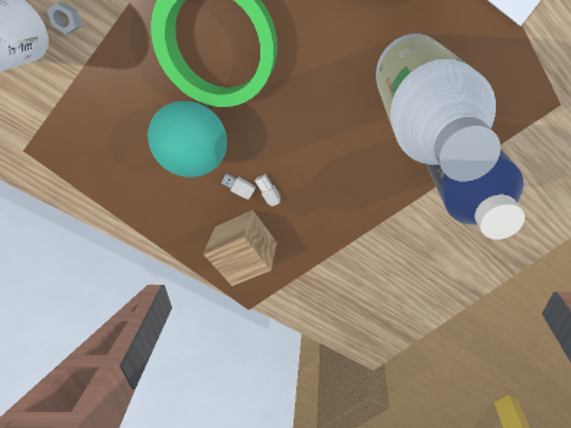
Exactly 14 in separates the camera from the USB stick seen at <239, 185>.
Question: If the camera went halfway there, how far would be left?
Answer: 7 in

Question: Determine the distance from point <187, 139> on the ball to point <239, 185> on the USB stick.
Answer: Around 3.3 in

